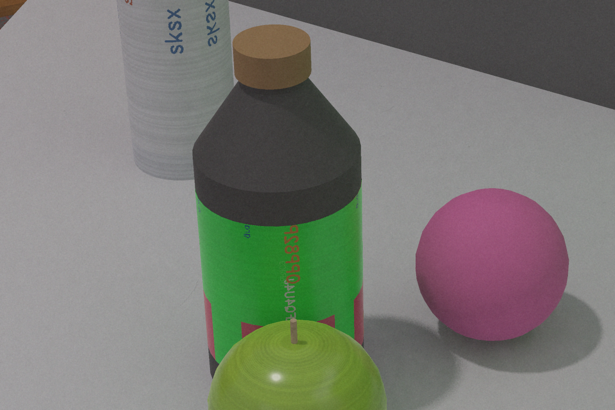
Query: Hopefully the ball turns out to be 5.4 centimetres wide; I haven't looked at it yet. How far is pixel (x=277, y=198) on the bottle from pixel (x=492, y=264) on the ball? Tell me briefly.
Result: I'd say 10.6 centimetres.
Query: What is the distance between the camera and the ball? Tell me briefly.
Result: The camera is 63.7 centimetres from the ball.
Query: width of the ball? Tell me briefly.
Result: 6.5 centimetres or so.
